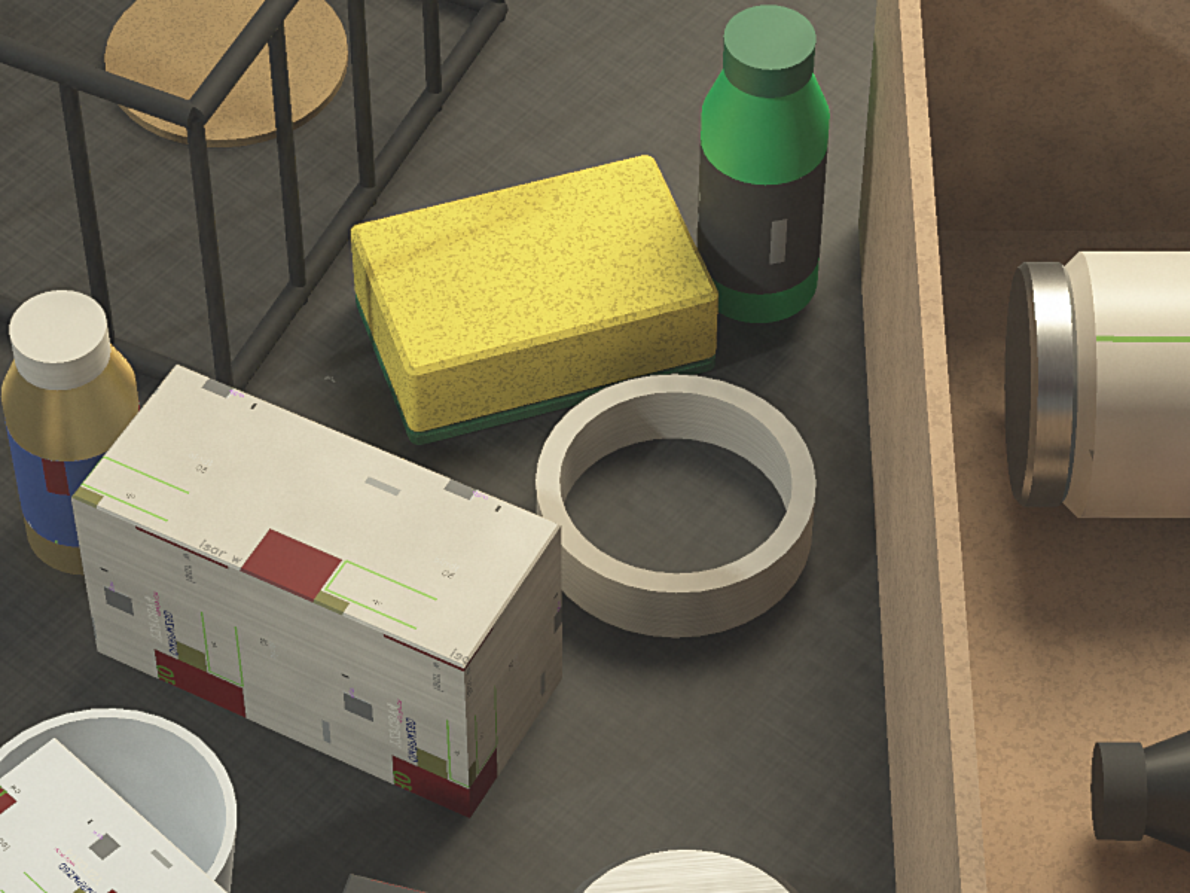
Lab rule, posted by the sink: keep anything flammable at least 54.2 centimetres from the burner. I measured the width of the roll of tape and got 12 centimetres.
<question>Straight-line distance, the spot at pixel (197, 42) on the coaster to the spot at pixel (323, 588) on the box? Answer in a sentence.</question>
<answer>The Euclidean distance from the spot at pixel (197, 42) on the coaster to the spot at pixel (323, 588) on the box measures 43.7 centimetres.</answer>
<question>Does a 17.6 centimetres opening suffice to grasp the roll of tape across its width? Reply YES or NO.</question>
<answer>YES.</answer>
